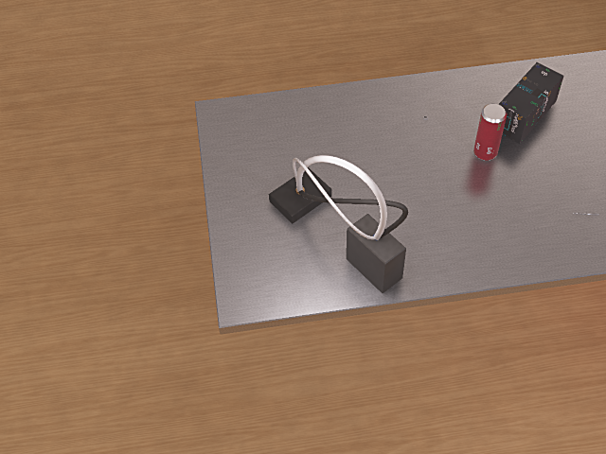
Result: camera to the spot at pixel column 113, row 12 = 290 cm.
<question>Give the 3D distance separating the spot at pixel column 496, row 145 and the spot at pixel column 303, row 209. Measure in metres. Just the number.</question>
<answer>0.39</answer>
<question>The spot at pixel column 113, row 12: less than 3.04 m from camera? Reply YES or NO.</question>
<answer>YES</answer>
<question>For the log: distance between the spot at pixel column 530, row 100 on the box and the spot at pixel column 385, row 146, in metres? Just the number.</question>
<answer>0.29</answer>
